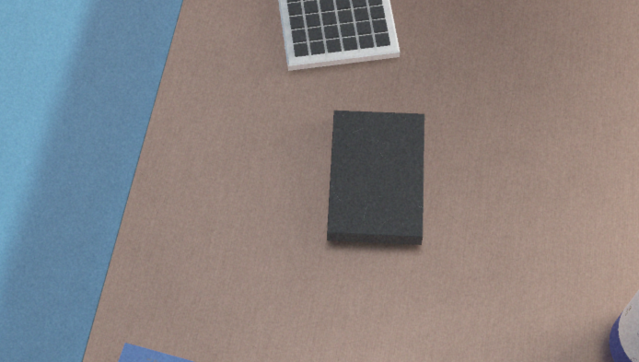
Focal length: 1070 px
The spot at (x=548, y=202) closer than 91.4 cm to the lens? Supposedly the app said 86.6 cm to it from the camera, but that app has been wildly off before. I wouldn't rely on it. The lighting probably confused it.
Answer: Nope
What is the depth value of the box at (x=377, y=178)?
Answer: ~115.7 cm
